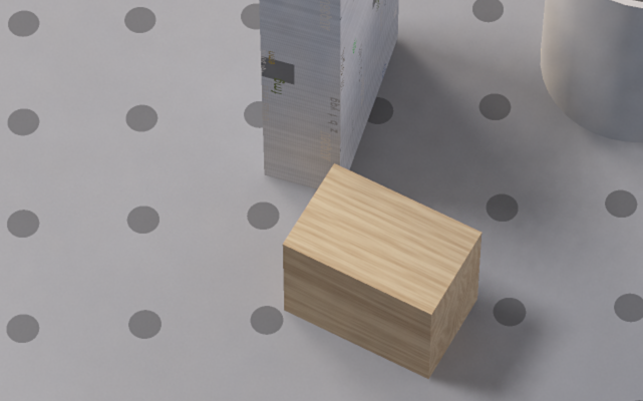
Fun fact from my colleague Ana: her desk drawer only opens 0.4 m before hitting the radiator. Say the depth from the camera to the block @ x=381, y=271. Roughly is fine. 1.6 m.
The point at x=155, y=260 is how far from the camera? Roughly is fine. 1.7 m.
